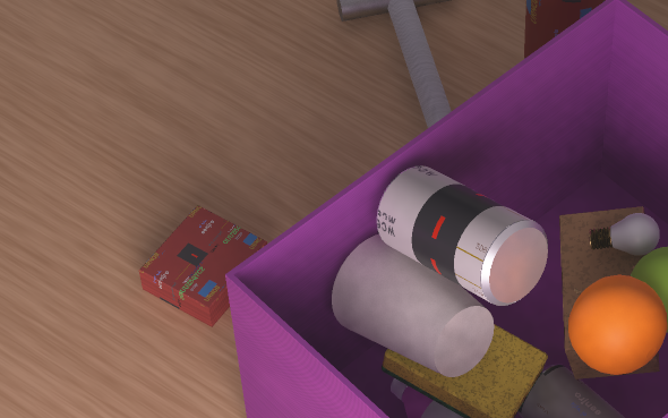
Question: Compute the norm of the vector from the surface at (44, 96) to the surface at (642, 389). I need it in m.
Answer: About 0.61 meters.

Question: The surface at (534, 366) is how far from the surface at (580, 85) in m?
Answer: About 0.24 meters.

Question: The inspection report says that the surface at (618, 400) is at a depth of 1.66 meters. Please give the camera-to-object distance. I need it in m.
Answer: 1.66 meters.

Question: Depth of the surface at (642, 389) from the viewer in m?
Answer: About 1.67 meters.

